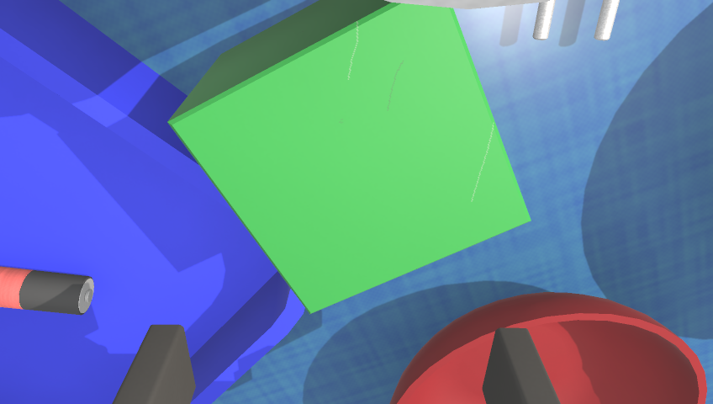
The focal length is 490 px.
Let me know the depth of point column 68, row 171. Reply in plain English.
Somewhere near 16.4 cm.
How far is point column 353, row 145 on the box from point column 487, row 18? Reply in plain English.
Approximately 7.7 cm.
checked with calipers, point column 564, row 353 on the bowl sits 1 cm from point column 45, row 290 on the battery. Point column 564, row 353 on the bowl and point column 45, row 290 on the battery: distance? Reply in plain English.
About 21.4 cm, going by the photo. Is 1 cm a typo?
